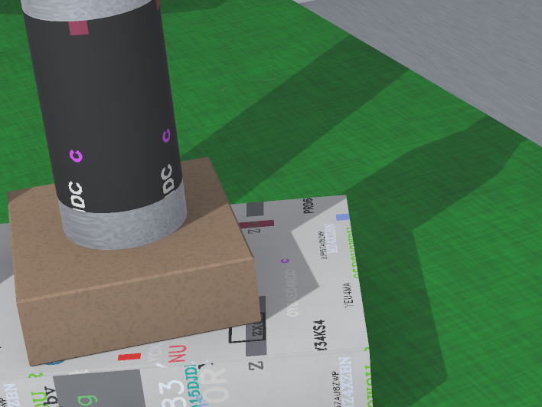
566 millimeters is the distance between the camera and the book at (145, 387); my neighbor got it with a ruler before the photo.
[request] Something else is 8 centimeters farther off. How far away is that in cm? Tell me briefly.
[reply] That would be 64.6 centimeters.
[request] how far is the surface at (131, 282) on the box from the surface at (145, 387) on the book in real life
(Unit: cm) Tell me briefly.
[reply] I get 4.9 centimeters.
